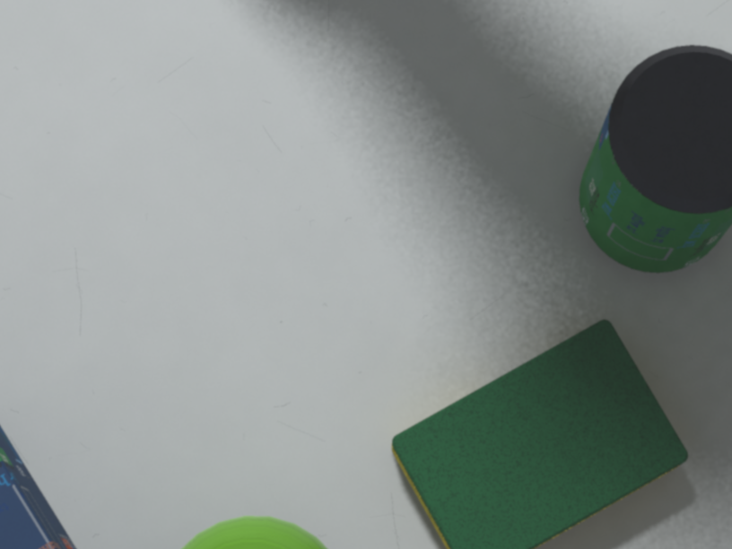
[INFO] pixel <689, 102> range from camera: 0.75 m
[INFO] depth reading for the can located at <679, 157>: 0.746 m
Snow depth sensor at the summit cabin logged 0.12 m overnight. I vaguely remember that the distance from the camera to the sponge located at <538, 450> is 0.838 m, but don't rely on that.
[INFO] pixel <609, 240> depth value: 0.837 m
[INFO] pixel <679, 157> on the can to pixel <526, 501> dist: 0.162 m
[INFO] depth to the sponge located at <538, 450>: 0.818 m
